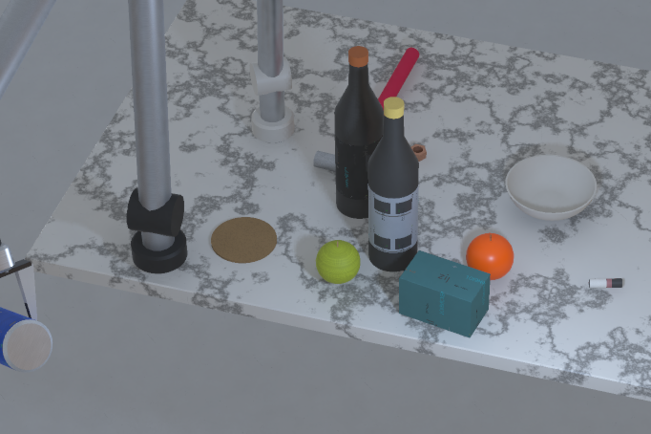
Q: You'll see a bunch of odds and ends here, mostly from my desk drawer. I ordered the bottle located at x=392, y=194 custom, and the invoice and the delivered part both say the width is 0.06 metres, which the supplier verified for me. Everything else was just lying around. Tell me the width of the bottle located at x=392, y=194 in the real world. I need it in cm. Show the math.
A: Physical size ≈ 6.0 cm (your figure)
So the width is 6.0 cm.
